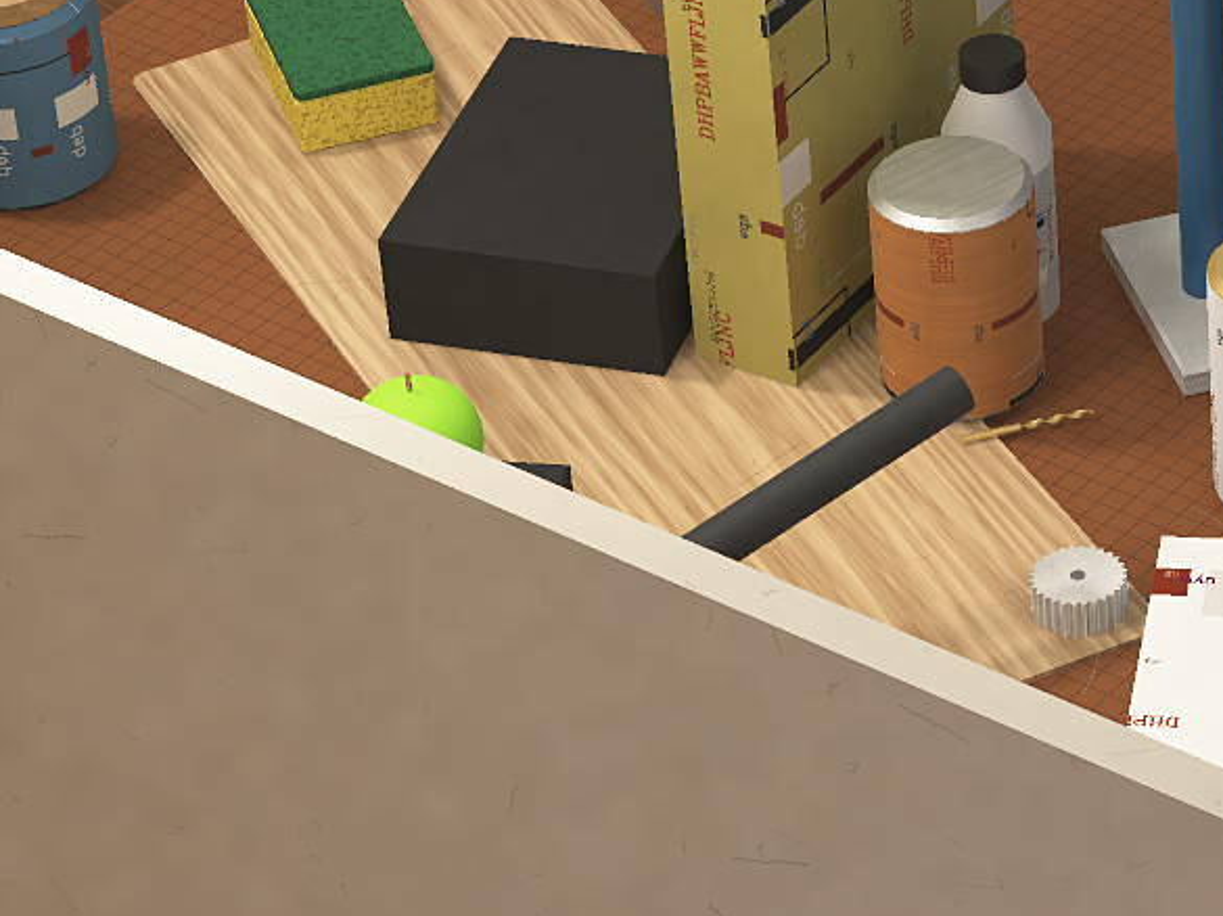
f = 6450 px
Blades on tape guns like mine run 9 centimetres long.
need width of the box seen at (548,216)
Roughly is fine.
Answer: about 13 centimetres
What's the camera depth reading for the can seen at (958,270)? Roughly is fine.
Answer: about 284 centimetres
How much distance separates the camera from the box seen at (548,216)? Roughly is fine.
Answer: about 293 centimetres
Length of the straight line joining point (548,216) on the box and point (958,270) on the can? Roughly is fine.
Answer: about 21 centimetres
